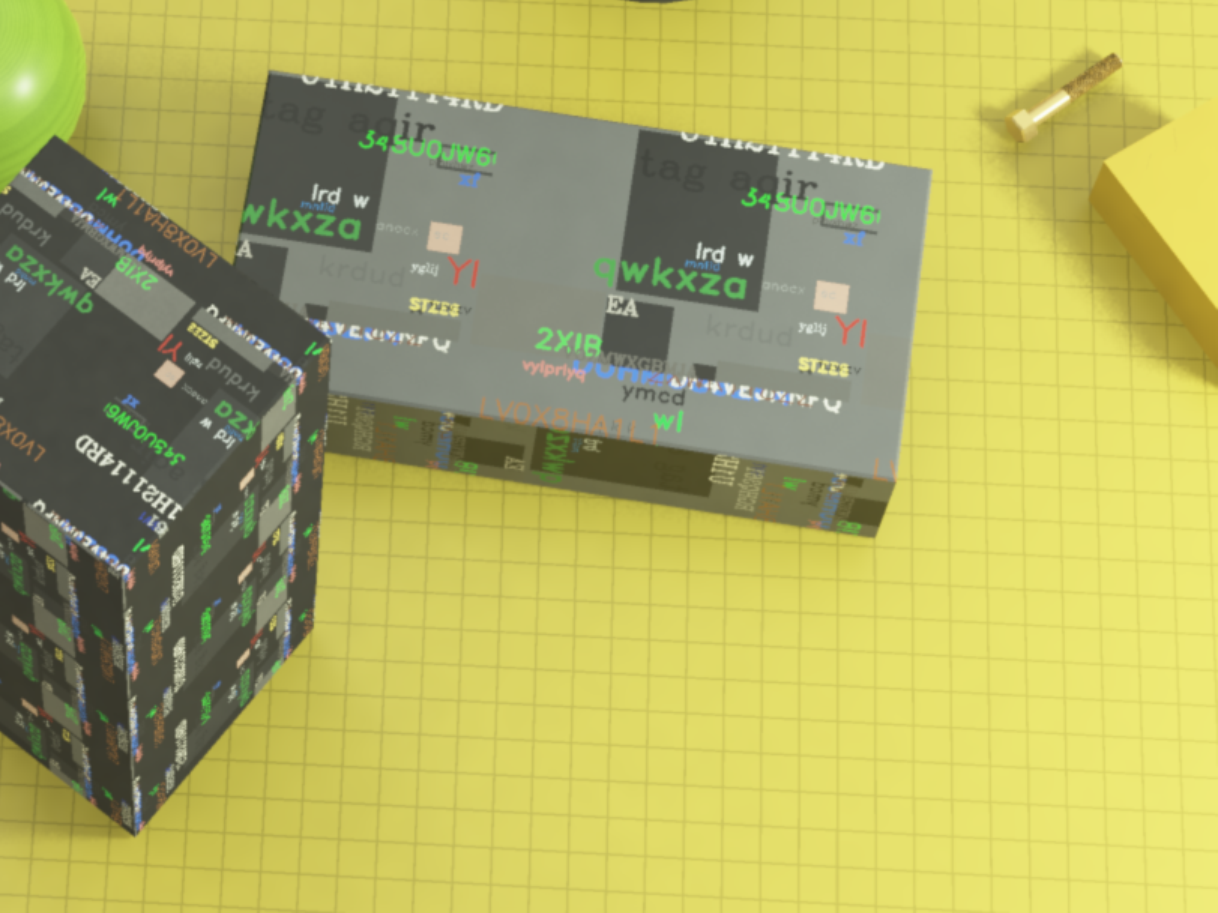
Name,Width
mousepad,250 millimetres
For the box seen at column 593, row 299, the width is 95 millimetres.
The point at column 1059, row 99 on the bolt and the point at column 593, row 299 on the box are 152 millimetres apart.
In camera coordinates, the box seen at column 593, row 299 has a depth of 1132 millimetres.
